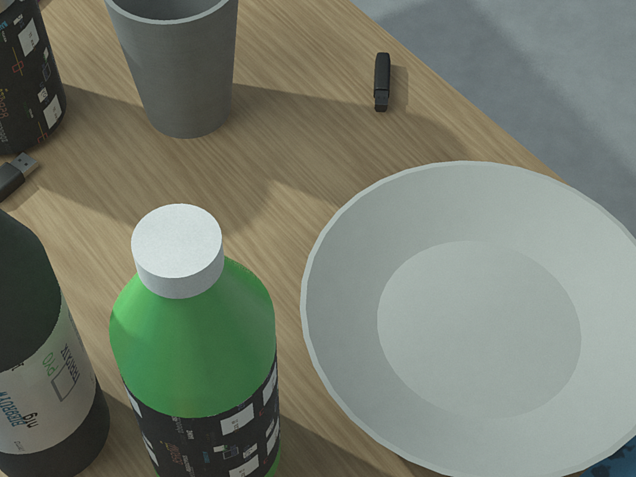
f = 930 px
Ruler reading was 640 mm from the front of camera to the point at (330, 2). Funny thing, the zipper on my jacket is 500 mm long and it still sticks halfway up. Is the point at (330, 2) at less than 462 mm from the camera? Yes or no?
No.

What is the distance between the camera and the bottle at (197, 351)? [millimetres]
326 mm.

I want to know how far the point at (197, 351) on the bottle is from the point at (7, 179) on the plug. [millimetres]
261 mm.

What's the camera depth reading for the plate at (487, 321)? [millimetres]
493 mm.

